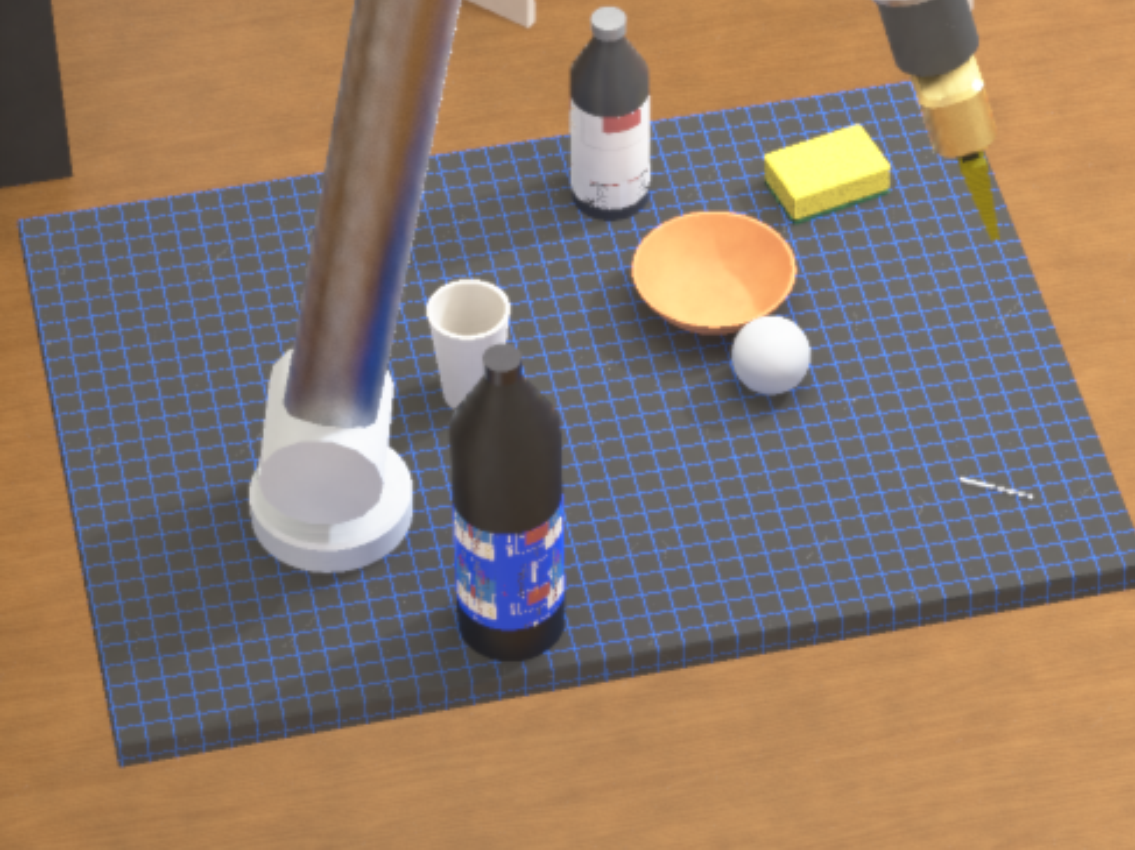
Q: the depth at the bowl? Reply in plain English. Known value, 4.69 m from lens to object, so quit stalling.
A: The bowl sits 4.69 m from the camera.
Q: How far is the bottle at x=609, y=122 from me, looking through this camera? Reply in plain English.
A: Along the camera's viewing axis, the bottle at x=609, y=122 is 4.65 m out.
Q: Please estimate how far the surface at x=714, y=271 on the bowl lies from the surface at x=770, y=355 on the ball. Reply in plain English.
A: Straight-line distance, the surface at x=714, y=271 on the bowl to the surface at x=770, y=355 on the ball: 0.19 m.
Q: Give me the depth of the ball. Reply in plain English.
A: Along the camera's viewing axis, the ball is 4.53 m out.
